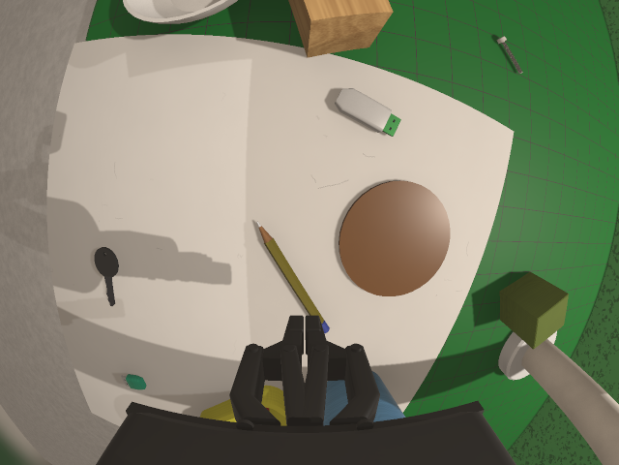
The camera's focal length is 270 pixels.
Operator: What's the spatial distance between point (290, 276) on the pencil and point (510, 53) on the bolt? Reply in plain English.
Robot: 272 millimetres
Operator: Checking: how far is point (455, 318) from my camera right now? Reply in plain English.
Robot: Around 217 millimetres.
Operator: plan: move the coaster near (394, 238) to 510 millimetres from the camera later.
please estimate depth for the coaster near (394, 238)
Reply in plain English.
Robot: 191 millimetres, roughly.
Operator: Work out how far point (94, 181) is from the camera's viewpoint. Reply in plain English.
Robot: Looks like 171 millimetres.
